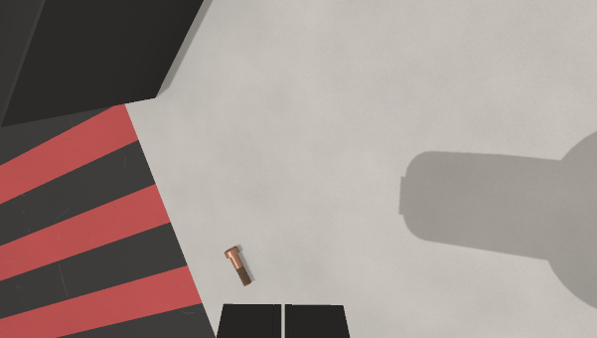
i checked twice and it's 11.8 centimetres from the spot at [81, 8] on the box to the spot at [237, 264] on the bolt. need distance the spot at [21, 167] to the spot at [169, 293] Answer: 10.3 centimetres
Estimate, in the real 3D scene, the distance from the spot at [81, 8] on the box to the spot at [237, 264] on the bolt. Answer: 11.8 centimetres
